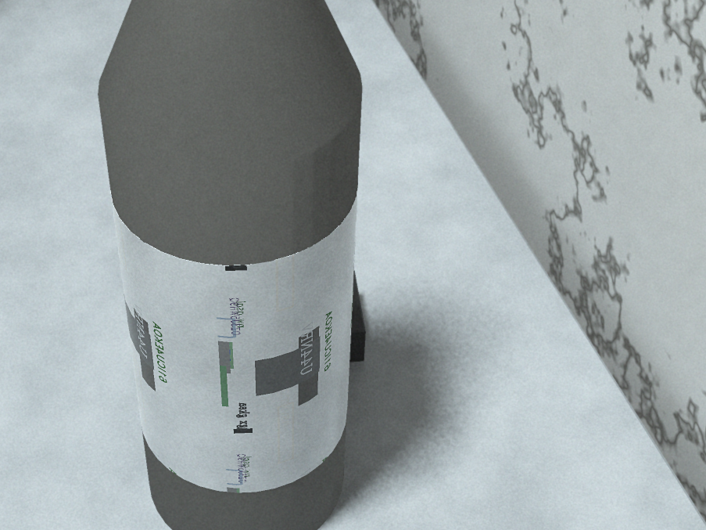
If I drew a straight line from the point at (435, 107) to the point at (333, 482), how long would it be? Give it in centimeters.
26.1 centimetres
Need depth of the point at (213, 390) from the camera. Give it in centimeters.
40 centimetres
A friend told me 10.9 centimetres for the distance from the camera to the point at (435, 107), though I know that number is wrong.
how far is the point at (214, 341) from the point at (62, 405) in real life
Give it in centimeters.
15.4 centimetres
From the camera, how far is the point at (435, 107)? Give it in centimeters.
66.5 centimetres
